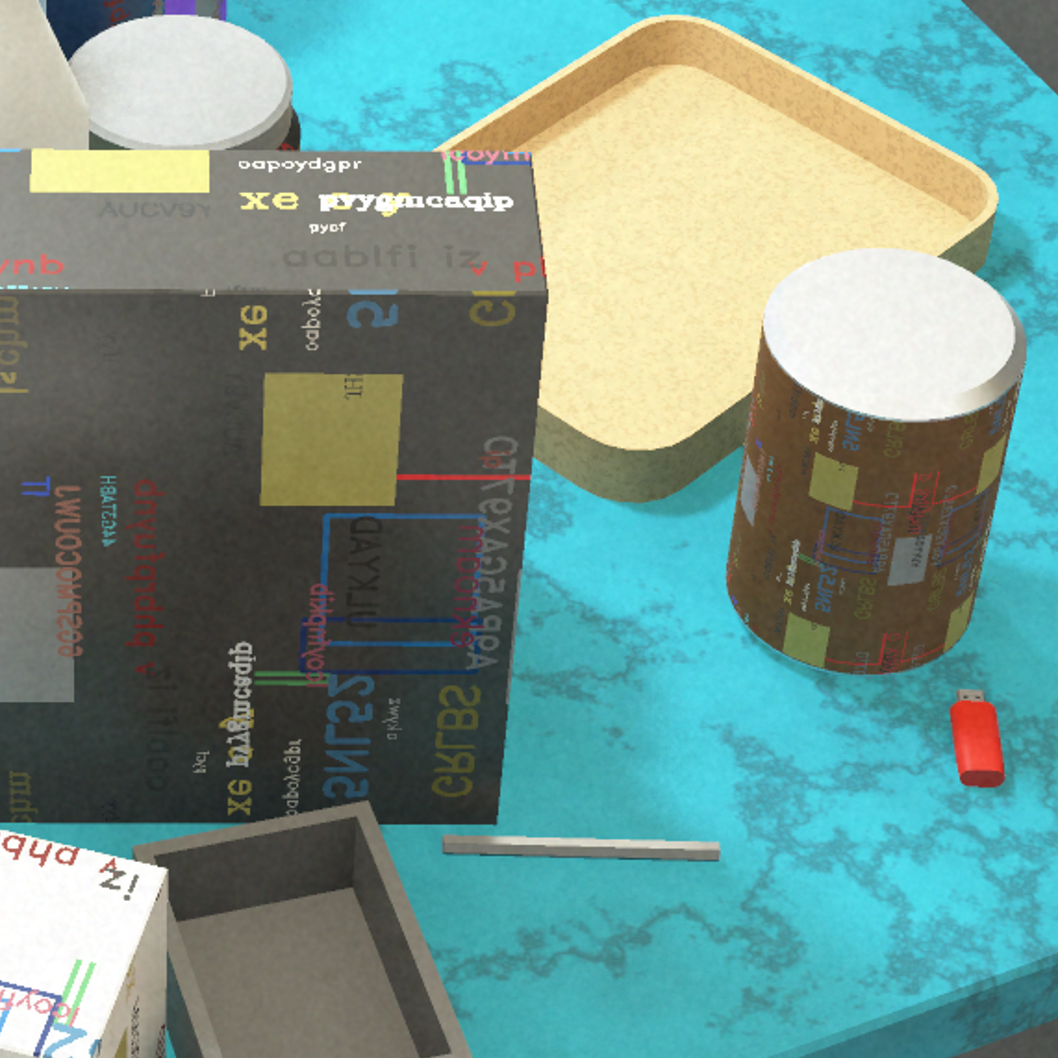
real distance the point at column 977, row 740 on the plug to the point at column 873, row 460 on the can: 3.7 in
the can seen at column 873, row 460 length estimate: 4.9 in
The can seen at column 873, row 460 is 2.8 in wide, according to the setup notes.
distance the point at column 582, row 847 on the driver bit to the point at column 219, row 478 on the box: 6.5 in
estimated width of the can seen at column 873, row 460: 2.8 in
